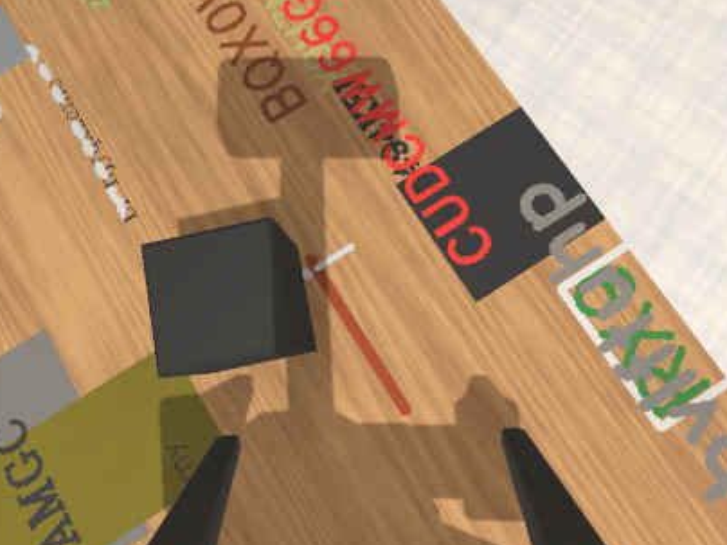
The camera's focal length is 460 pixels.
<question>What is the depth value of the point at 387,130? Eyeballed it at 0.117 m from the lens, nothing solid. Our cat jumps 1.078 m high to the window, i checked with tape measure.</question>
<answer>0.175 m.</answer>
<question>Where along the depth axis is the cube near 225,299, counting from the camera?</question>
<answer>0.127 m.</answer>
